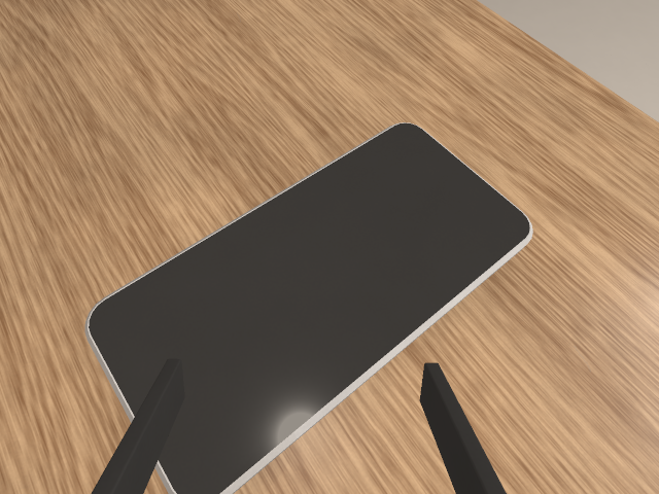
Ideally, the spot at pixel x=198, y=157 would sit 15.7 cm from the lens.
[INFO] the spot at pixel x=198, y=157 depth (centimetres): 17.6
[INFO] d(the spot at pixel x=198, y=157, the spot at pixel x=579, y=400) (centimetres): 17
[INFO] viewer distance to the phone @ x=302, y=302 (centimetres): 13.9
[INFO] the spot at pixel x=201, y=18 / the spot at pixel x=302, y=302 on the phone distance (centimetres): 18
